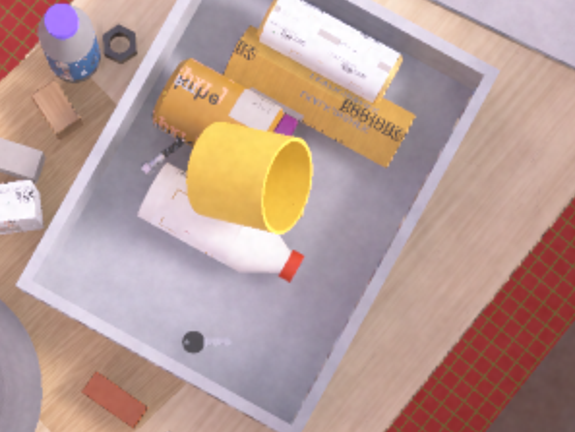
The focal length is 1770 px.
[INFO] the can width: 0.05m
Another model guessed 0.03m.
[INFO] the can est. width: 0.05m
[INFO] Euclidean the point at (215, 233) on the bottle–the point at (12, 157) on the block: 0.21m
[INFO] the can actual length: 0.13m
